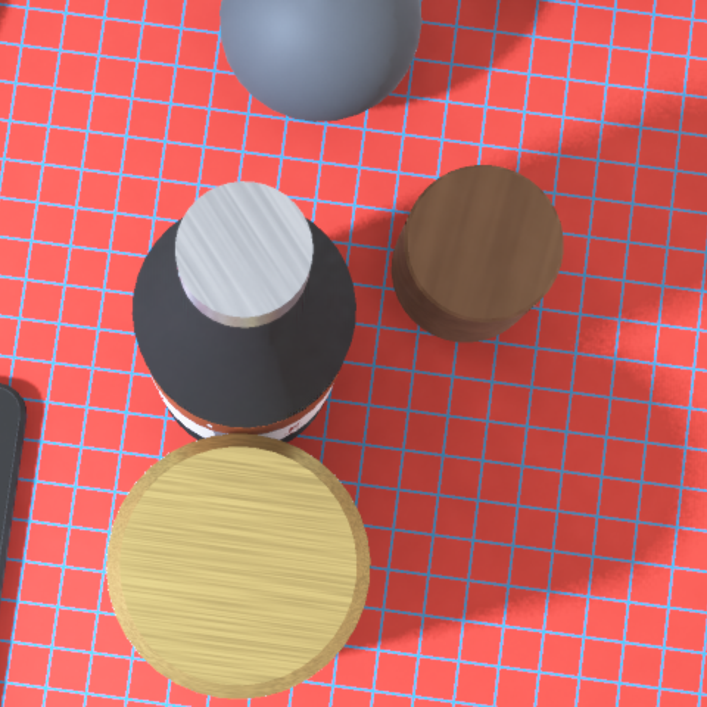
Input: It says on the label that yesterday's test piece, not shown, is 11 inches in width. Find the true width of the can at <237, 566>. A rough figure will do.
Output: 3 inches
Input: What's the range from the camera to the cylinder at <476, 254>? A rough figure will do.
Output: 23 inches
